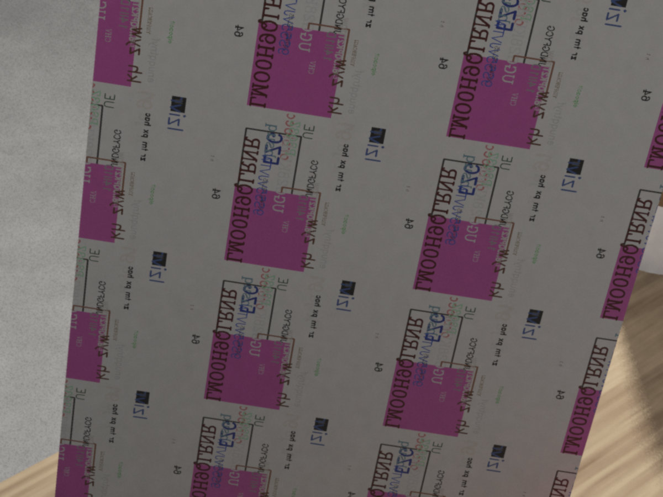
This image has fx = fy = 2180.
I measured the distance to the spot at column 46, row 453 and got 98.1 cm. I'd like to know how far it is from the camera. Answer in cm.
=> 98.1 cm.
